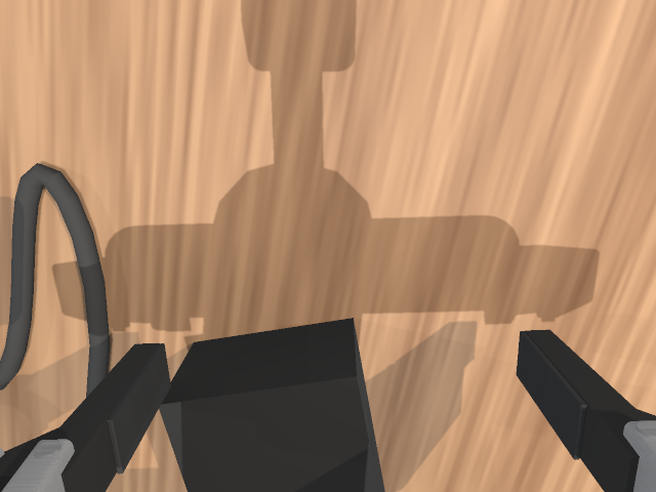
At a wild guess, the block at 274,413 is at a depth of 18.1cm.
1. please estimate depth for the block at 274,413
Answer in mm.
137
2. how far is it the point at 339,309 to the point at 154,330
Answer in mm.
66
